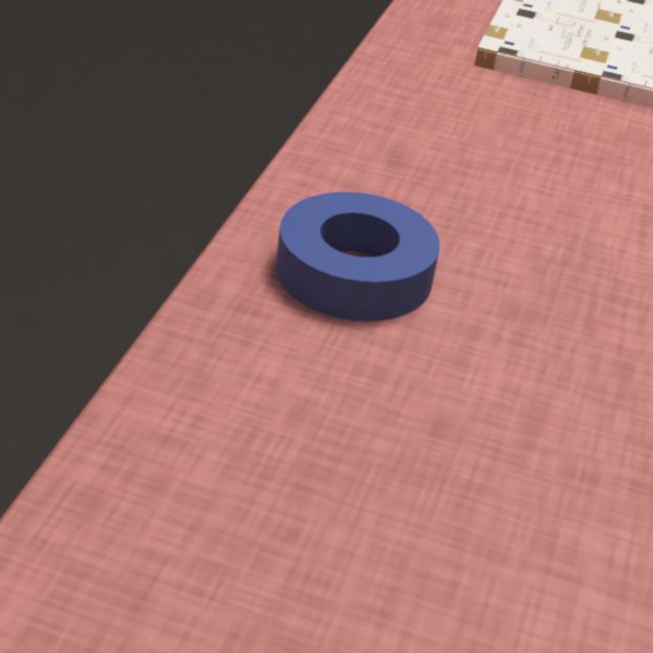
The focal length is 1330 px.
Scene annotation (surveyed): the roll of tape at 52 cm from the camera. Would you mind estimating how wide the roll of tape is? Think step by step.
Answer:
Distance ≈ 52.0 cm (as stated)
Edges: (278, 243), (435, 269)
Size in pixels = √((435 - 278)² + (269 - 243)²) = 159 px
Physical size = distance · size in pixels / focal length = 52.0 · 159 / 1330 = 6.2 cm
